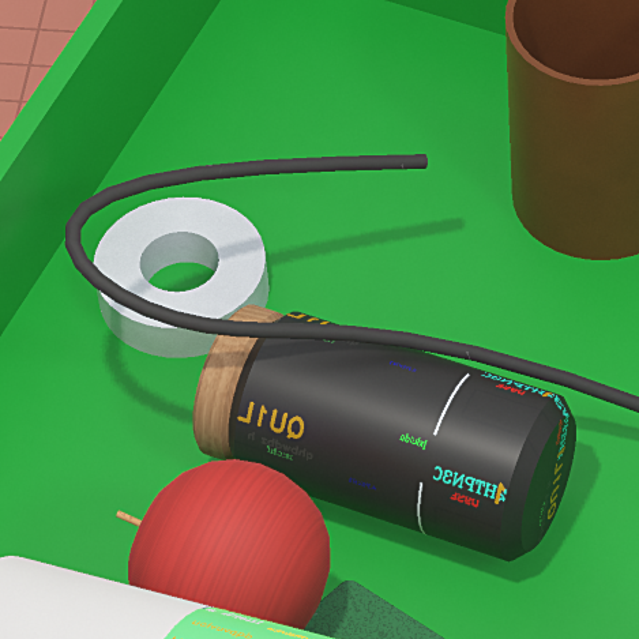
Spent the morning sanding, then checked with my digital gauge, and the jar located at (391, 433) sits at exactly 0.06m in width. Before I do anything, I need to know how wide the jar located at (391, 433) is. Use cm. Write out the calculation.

Real span = 6.0 cm (given)
There's nothing to calculate: the width is 6.0 cm.
